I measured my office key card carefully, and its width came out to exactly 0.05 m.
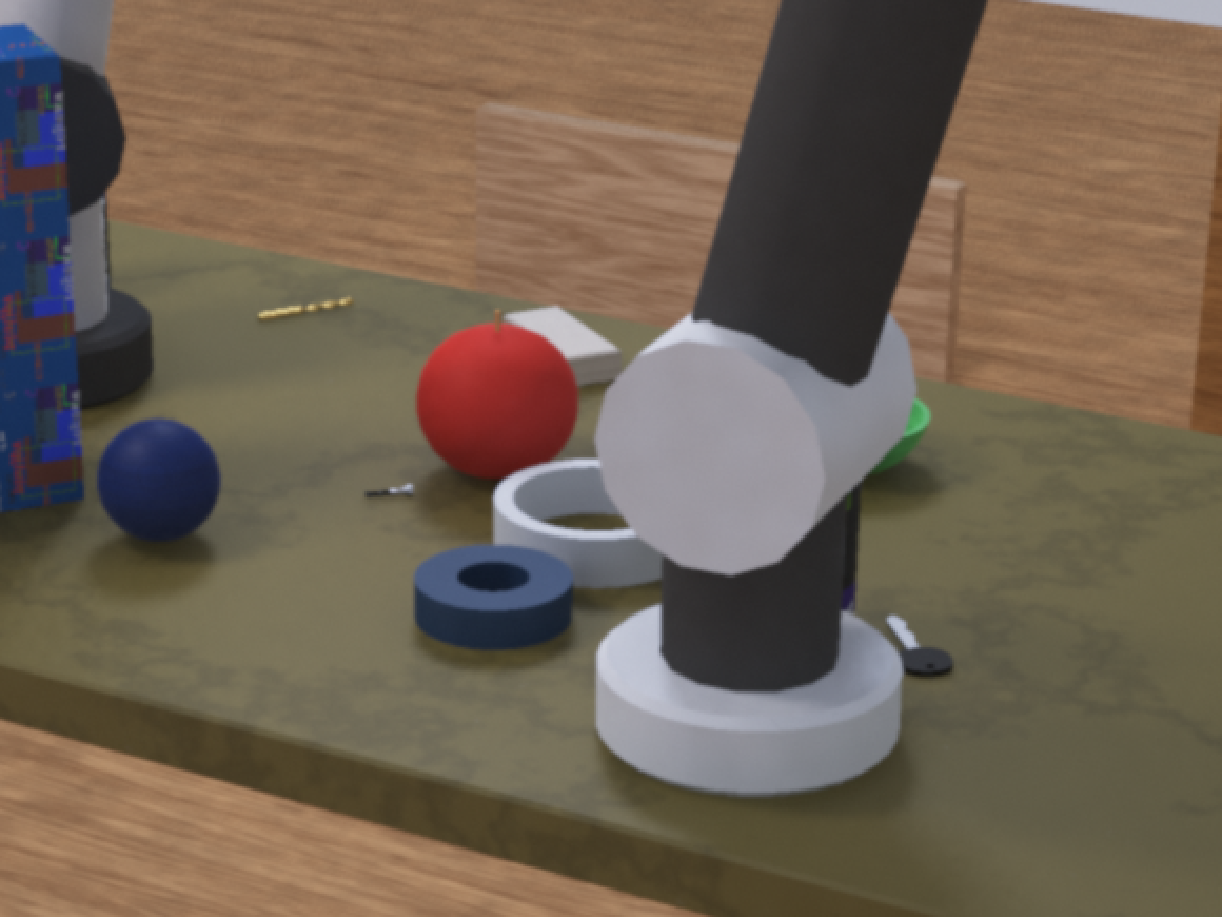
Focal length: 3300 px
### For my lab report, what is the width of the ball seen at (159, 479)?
approx. 0.06 m

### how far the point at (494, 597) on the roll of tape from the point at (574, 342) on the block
approx. 0.32 m

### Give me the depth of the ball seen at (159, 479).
approx. 1.49 m

